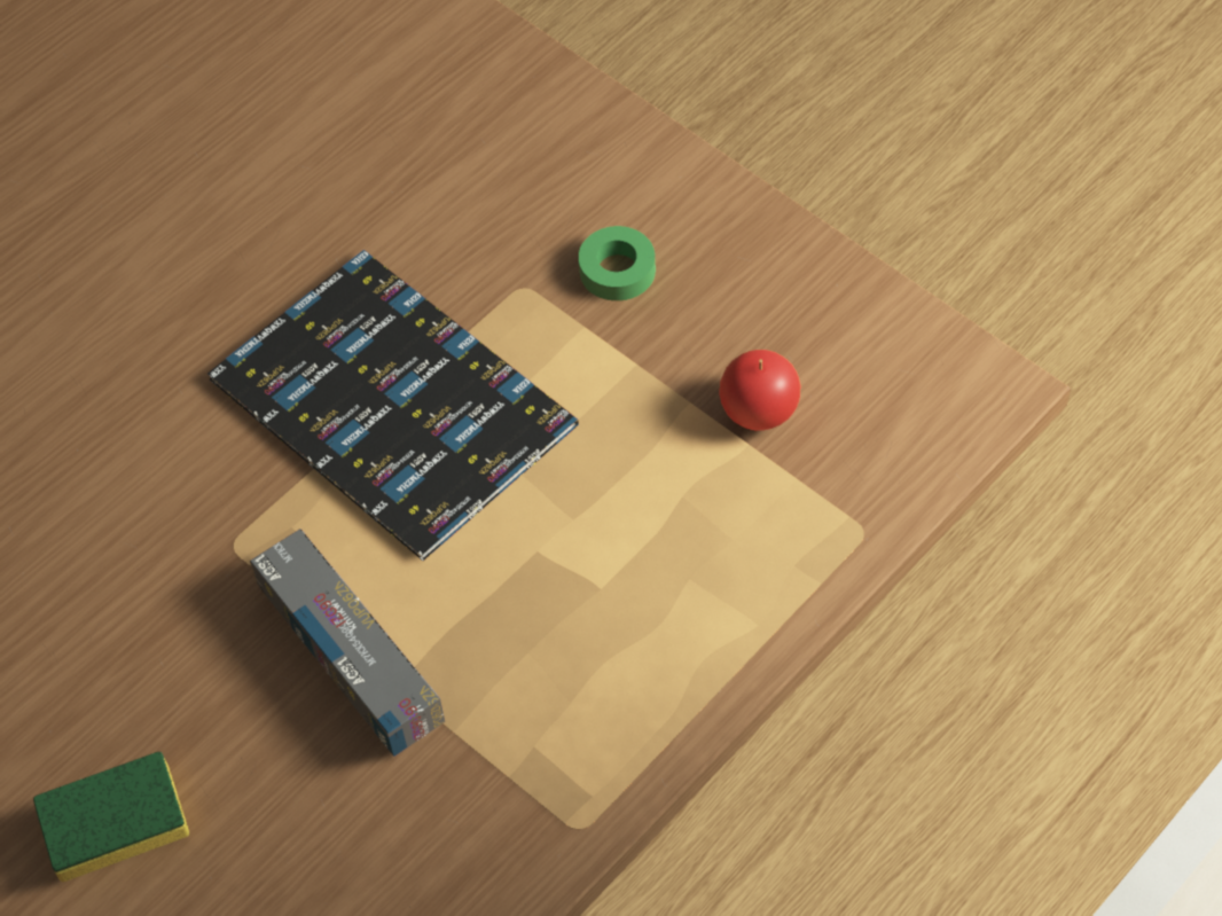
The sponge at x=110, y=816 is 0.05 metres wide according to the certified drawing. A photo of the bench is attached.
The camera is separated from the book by 1.4 metres.
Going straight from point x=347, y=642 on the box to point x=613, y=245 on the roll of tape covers 0.33 metres.
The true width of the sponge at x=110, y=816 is 0.05 metres.
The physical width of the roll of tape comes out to 0.05 metres.
